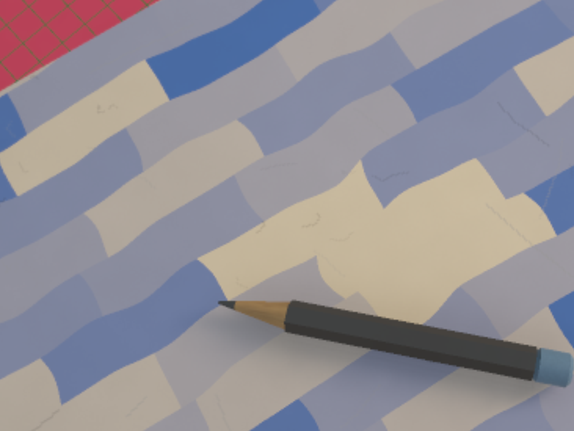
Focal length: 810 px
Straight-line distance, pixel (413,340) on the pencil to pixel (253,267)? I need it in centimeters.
5.1
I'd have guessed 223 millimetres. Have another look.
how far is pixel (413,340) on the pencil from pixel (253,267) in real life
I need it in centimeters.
5.1
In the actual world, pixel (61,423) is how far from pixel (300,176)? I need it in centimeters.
9.5
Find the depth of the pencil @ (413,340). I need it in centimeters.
21
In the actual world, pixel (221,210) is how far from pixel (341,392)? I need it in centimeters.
6.2
